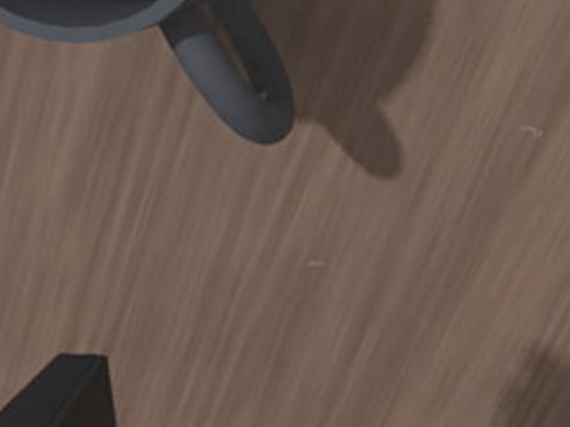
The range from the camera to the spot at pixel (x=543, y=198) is 0.238 meters.
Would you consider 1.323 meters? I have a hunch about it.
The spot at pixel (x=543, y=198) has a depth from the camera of 0.238 meters.
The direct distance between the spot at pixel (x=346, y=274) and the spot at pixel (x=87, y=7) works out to 0.114 meters.
